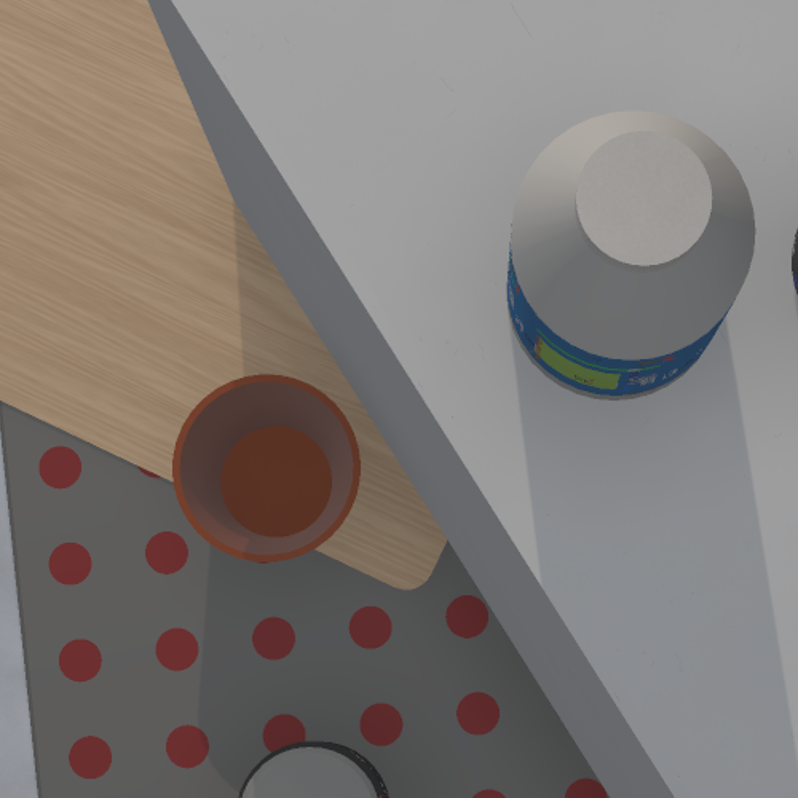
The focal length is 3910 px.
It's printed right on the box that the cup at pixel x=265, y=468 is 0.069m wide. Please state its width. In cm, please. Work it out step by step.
True span = 6.9 cm (given)
So the width is 6.9 cm.
